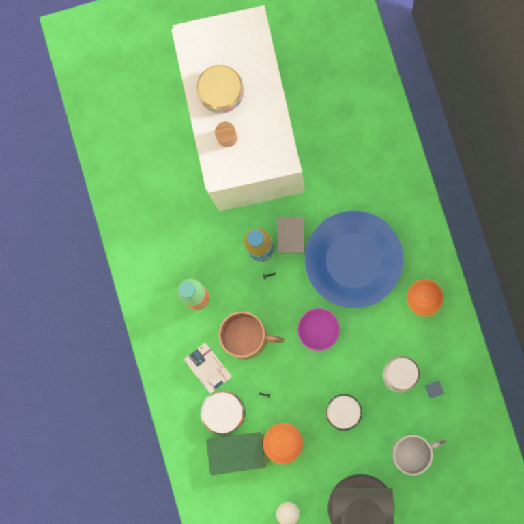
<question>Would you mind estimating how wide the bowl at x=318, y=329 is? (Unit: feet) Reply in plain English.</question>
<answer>The span of the bowl at x=318, y=329 from edge to edge is 0.3 ft.</answer>
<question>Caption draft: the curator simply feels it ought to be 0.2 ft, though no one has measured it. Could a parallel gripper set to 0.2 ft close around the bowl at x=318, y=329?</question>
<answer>No</answer>
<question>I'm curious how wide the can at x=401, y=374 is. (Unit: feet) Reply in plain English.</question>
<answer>Width-wise, the can at x=401, y=374 comes in at 0.2 ft.</answer>
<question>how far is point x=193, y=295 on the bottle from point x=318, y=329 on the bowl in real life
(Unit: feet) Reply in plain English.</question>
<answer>The distance from point x=318, y=329 on the bowl to point x=193, y=295 on the bottle is 0.9 ft.</answer>
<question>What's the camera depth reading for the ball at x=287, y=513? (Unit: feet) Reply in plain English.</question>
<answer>The camera depth at the ball at x=287, y=513 is 7.3 ft.</answer>
